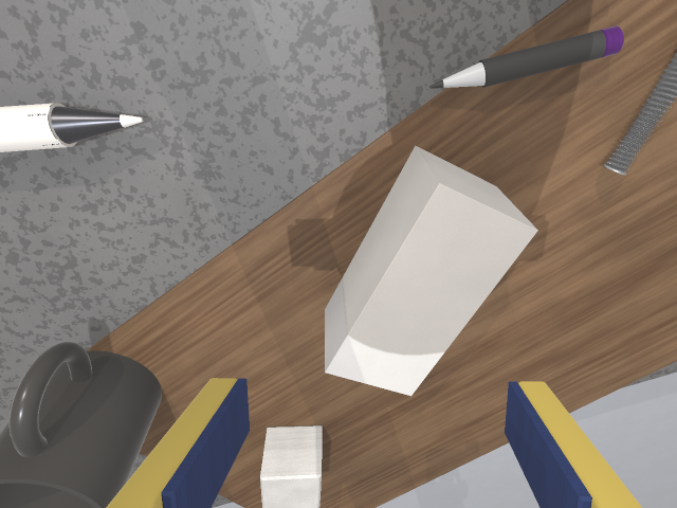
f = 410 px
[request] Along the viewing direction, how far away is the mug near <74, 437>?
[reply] 0.216 meters.
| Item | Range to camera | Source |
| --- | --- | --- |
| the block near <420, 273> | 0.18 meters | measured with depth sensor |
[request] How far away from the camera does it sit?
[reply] 0.18 meters.
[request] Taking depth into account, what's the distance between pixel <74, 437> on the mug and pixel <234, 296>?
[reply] 0.102 meters.
